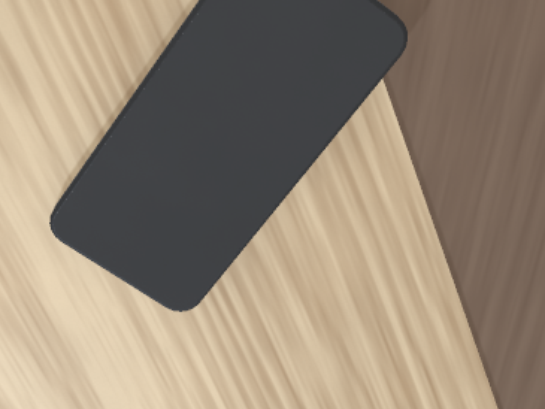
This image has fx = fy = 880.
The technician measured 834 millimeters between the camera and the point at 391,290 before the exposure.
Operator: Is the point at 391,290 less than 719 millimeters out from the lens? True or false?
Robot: false
